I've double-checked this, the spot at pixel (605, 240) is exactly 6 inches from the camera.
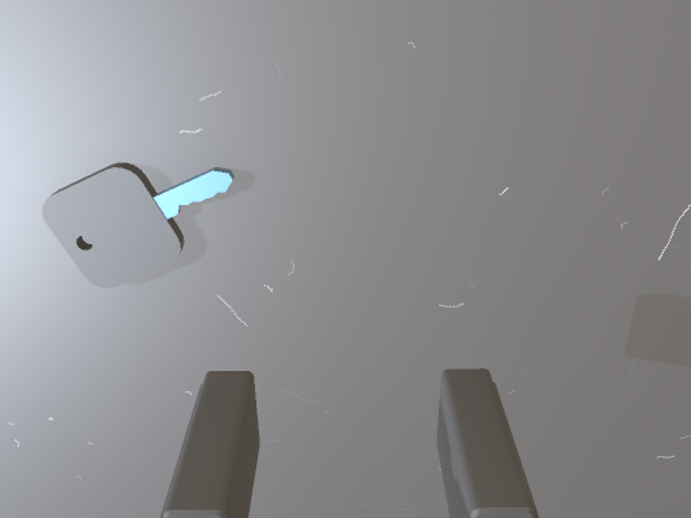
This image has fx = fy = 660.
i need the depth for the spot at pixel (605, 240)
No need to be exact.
The camera is separated from the spot at pixel (605, 240) by 6 inches.
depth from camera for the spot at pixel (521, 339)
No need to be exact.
The z-distance from the camera to the spot at pixel (521, 339) is 7 inches.
